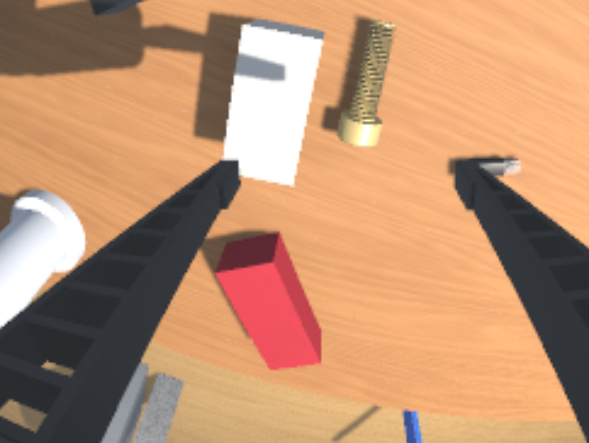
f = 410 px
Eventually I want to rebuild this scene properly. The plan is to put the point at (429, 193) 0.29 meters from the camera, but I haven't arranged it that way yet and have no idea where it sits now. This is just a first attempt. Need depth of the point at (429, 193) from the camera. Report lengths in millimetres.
337 mm

